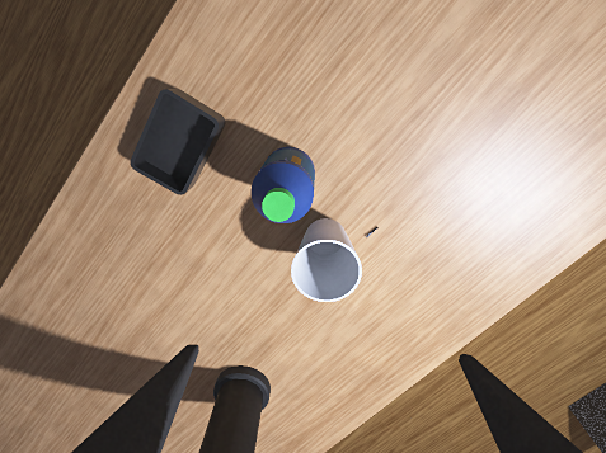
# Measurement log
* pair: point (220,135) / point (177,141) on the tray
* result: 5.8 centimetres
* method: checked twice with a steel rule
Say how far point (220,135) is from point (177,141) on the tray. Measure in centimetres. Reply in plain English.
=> That's given as 5.8 centimetres.
